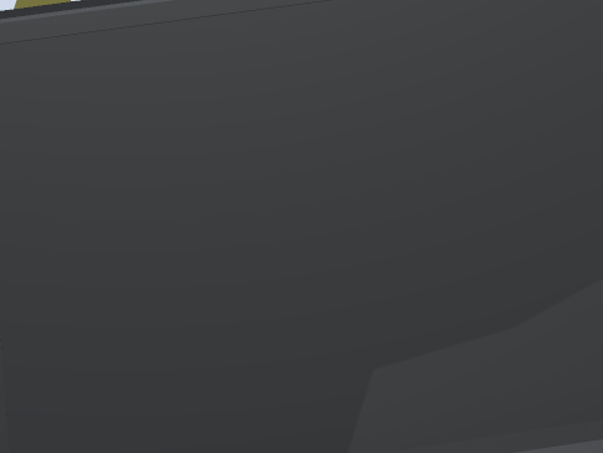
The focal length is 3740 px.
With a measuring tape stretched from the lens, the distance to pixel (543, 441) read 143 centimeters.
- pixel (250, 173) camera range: 134 centimeters
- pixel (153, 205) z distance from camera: 134 centimeters
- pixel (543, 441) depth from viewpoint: 143 centimeters
